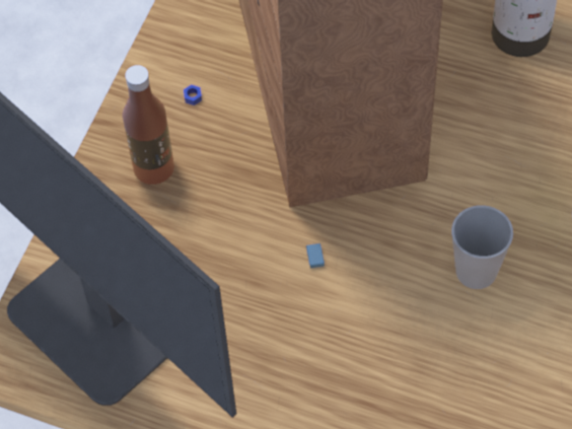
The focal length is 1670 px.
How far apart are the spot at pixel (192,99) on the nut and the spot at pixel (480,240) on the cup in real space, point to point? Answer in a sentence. I'd say 48 cm.
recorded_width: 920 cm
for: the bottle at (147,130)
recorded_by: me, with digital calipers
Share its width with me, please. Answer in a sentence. About 6 cm, going by the photo. Is 920 cm a typo?
